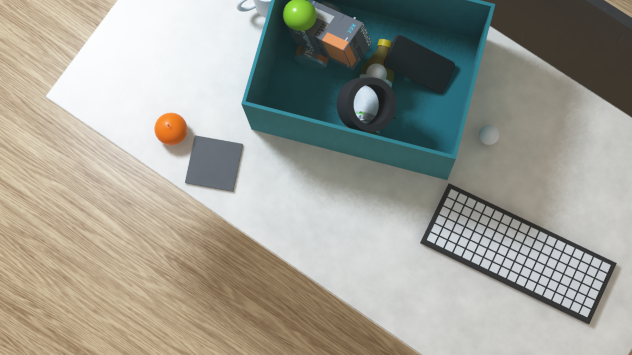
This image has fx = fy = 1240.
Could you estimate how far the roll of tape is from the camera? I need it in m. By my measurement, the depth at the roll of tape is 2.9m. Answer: 2.9
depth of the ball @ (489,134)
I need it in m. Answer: 2.98
